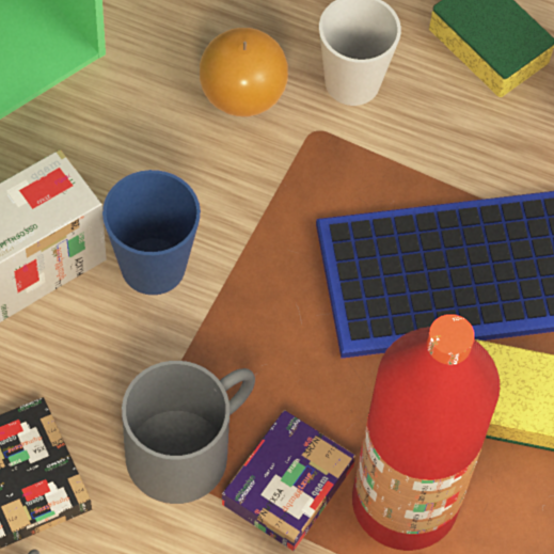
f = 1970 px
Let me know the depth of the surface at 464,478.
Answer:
The depth is 4.9 ft.
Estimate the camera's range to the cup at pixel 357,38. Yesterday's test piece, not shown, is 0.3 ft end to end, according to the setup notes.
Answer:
The depth is 5.8 ft.
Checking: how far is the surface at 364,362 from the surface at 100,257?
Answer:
roughly 0.8 ft
